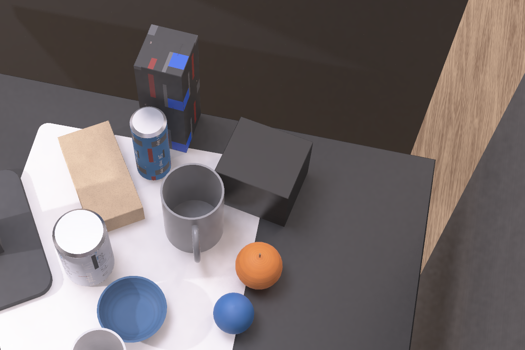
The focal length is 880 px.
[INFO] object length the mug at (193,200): 0.4 ft
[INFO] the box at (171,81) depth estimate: 4 ft
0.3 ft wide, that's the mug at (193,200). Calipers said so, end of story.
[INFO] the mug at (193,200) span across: 0.3 ft
